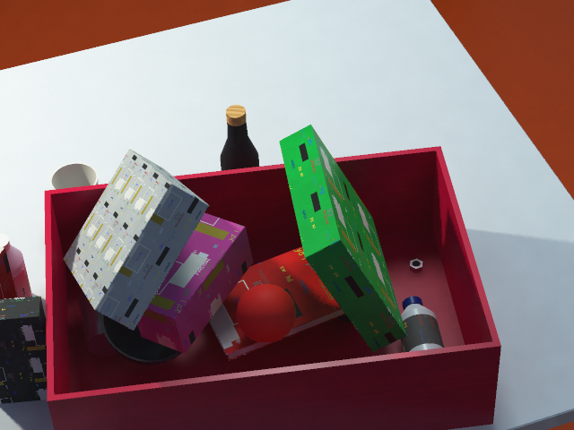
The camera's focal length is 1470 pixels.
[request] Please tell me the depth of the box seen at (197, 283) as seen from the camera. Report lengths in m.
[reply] 2.03 m
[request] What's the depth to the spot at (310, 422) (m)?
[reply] 2.01 m
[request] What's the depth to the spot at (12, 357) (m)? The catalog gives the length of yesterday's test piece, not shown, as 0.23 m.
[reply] 2.05 m
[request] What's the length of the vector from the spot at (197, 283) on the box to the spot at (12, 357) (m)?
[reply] 0.28 m
